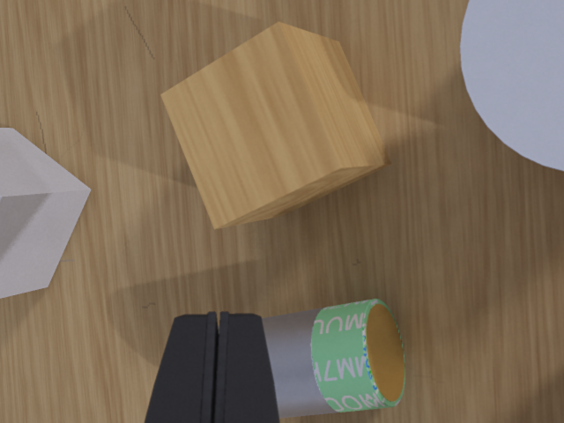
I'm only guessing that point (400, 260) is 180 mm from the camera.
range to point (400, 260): 186 mm.
